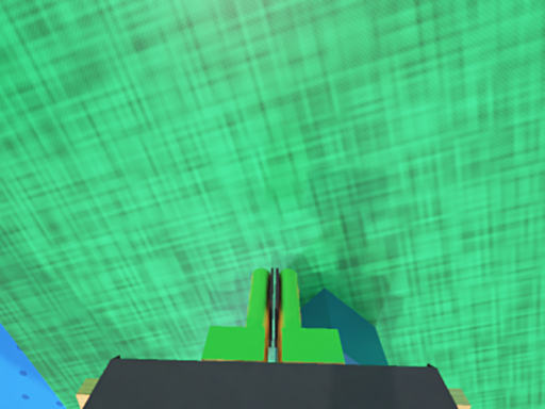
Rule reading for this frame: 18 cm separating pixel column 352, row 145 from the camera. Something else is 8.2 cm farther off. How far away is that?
26.2 cm
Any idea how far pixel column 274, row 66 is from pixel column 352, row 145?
6.2 cm
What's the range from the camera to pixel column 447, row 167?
18.3 cm
